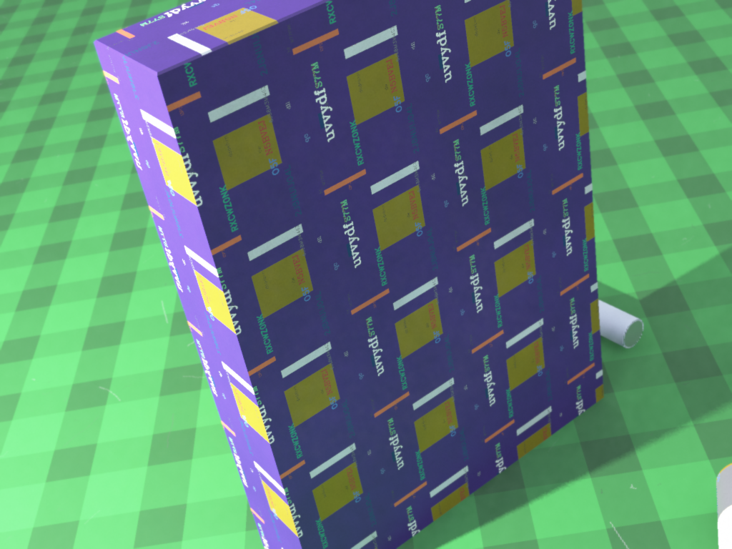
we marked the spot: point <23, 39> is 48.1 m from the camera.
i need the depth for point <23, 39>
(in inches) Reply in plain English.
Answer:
That 48.1 m doesn't fit this picture. I'd estimate 48.1 inches.
